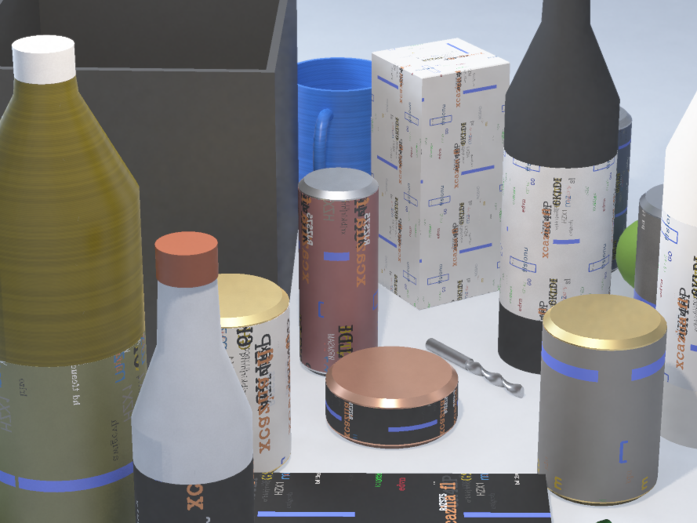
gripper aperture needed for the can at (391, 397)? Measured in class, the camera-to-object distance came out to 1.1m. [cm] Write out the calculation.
Depth = 110.0 cm (given)
Edge pixels: (325, 397), (457, 397)
Span in the image = 457 - 325 = 132 px
Focal length ≈ 2060 px
Physical span = depth × span in the image / focal length = 110.0 × 132 / 2060 = 7.0 cm
